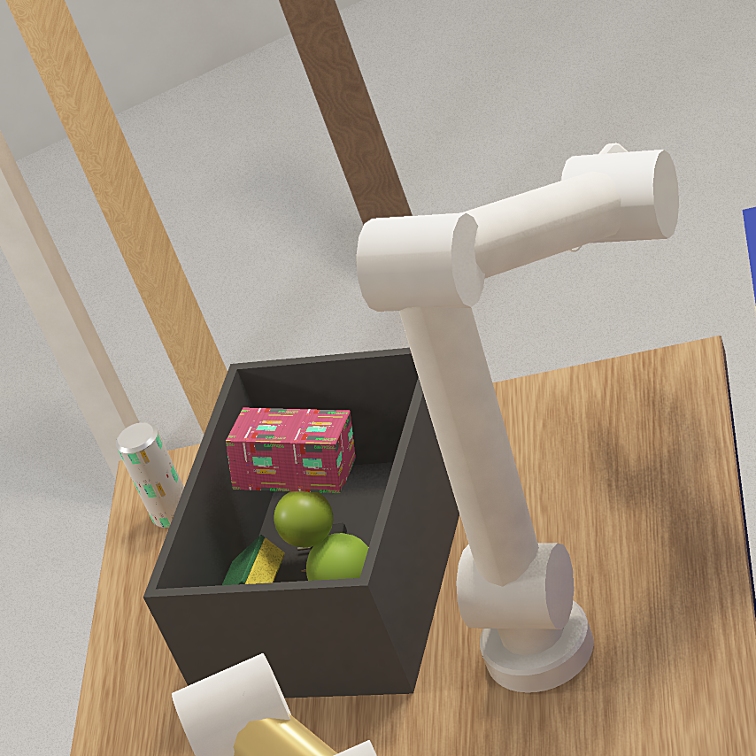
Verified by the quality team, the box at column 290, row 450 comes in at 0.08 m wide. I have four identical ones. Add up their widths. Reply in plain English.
That would be 0.32 m.
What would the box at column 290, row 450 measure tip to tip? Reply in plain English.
0.12 m.
